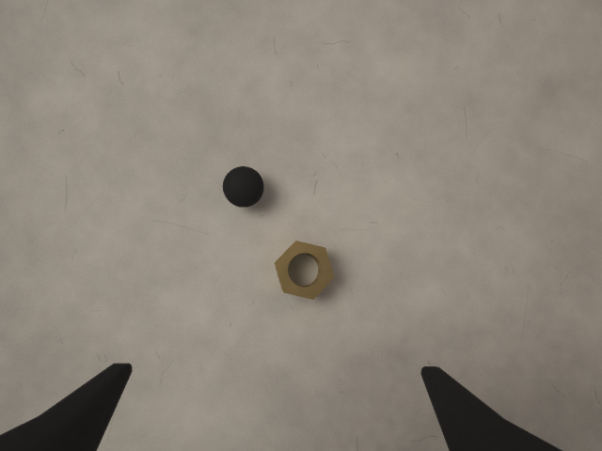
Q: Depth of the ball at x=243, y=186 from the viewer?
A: About 245mm from the camera.
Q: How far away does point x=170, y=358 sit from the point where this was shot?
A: It's about 255mm away.
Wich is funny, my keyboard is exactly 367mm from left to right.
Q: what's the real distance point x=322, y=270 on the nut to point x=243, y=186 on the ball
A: Somewhere around 68mm.
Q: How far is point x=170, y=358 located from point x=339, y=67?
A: Roughly 218mm.
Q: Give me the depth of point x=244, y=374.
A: Looks like 258mm.
